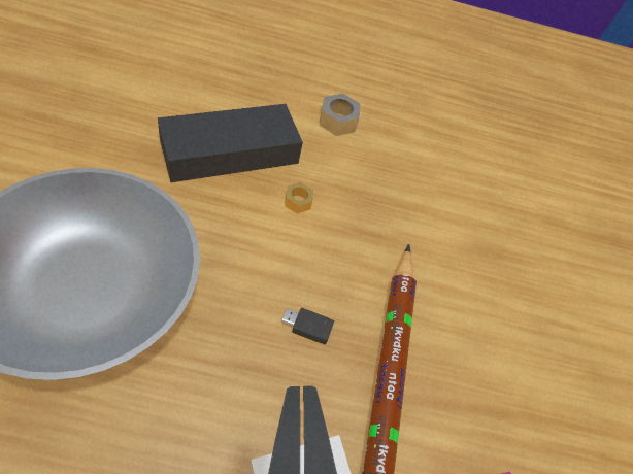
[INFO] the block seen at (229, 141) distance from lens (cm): 31.3
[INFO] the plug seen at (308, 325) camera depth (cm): 26.9
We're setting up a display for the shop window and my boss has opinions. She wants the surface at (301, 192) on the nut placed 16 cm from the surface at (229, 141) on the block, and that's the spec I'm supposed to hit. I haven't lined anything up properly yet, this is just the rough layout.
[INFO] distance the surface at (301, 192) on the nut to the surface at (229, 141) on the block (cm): 5.3
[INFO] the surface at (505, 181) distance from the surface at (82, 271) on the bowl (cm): 27.7
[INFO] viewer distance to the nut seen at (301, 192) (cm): 32.1
